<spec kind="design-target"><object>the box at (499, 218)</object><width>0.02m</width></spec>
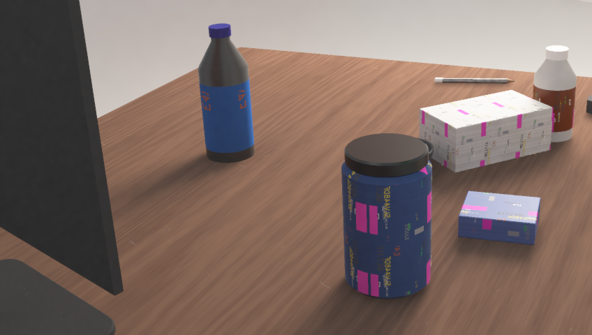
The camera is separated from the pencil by 1.448m.
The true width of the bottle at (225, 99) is 0.067m.
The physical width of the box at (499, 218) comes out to 0.084m.
